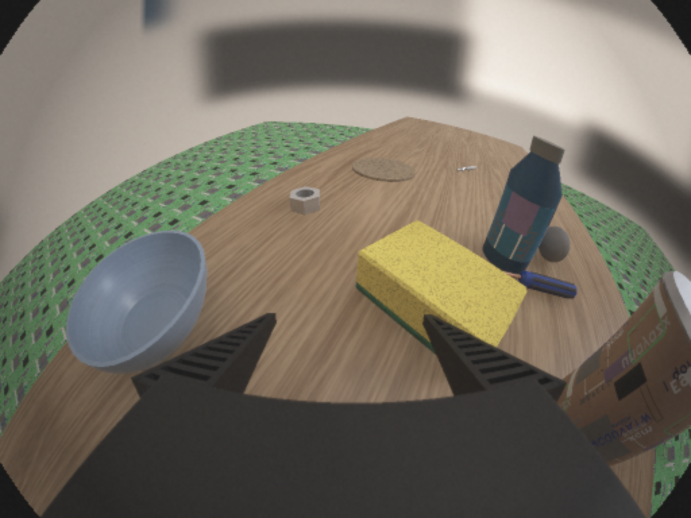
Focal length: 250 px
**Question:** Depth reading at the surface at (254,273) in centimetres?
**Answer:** 19.3 cm

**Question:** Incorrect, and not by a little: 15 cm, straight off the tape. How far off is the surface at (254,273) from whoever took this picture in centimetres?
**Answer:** 15 cm

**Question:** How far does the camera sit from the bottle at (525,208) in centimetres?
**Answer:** 12.6 cm

